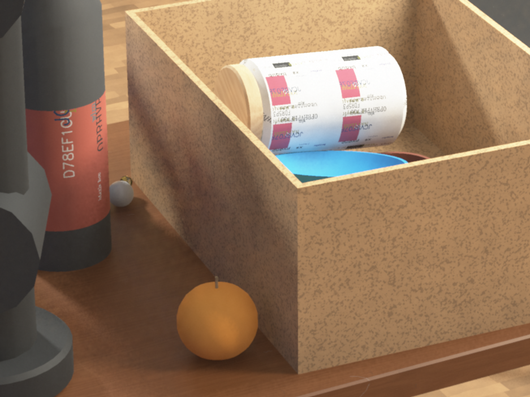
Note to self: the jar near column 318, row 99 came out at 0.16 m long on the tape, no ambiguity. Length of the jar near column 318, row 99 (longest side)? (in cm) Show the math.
Real size ≈ 16.0 cm (given)
So the length is 16.0 cm.
